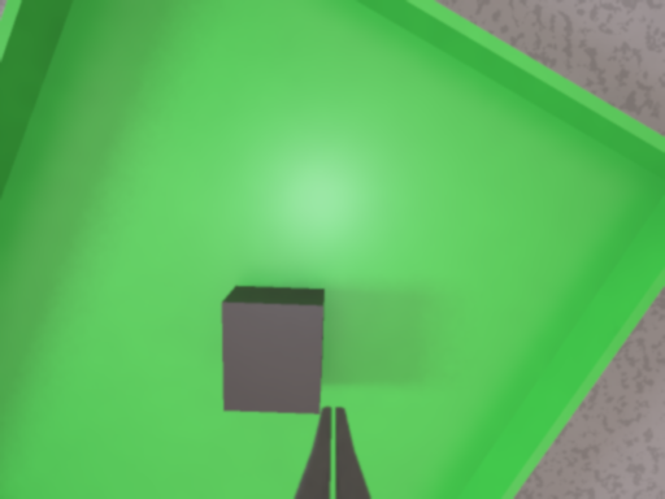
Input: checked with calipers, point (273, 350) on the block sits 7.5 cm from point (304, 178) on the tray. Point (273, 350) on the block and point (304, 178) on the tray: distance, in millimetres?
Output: Straight line: 75 mm.
